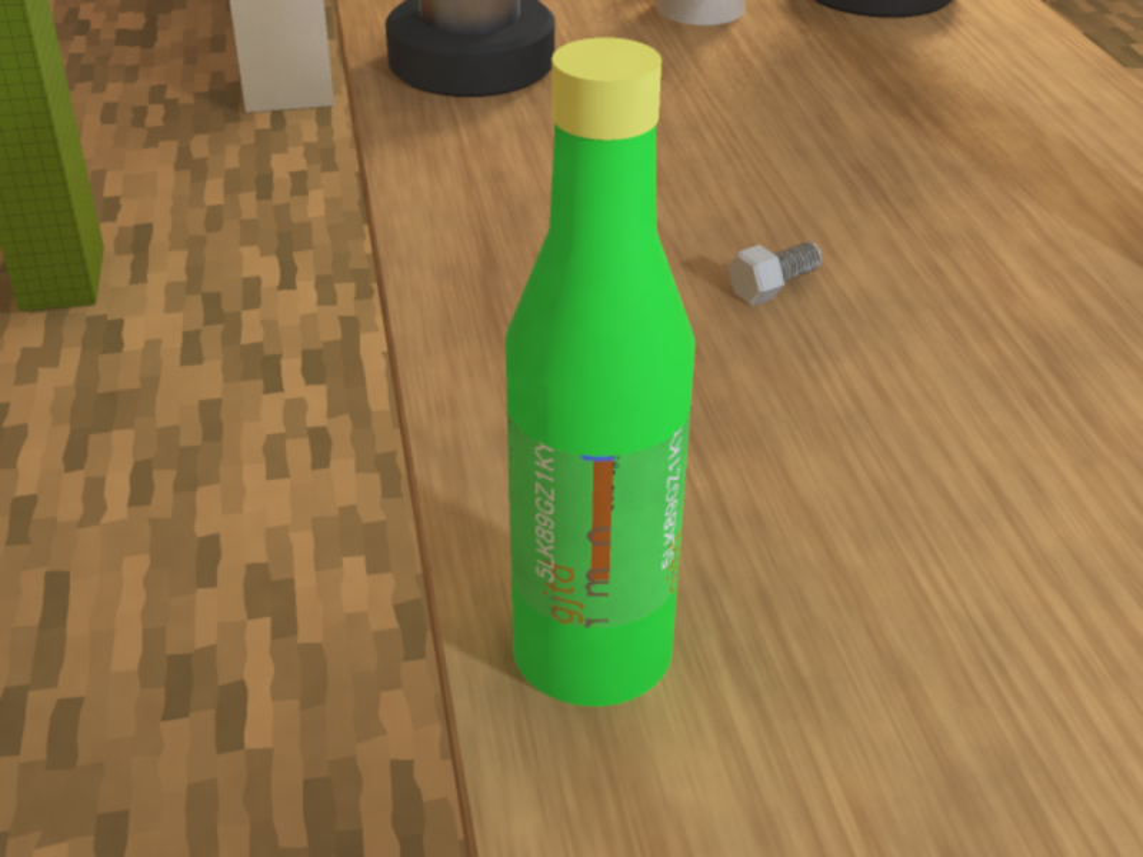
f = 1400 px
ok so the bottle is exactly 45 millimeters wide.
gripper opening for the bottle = 45 millimeters
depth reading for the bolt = 551 millimeters
